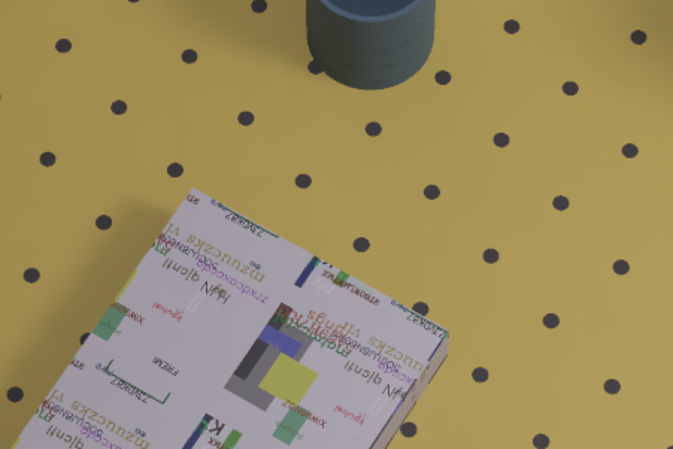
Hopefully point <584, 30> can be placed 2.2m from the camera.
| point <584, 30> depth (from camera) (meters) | 2.23 |
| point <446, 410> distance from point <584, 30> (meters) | 0.23 |
